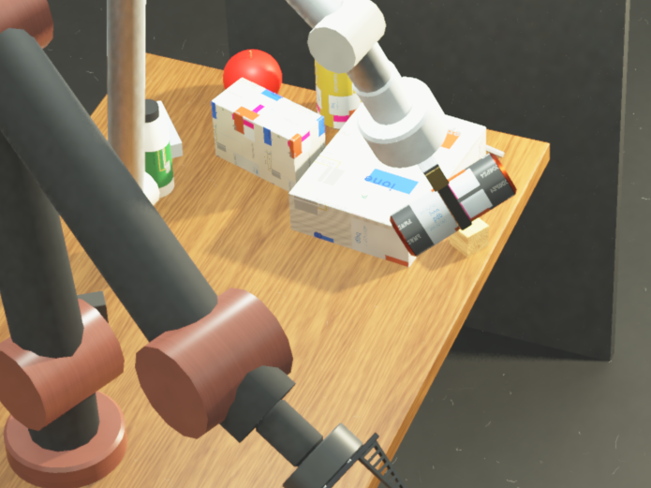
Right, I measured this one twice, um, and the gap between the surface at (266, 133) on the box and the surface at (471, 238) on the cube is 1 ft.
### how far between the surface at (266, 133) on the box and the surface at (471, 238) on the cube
1 ft

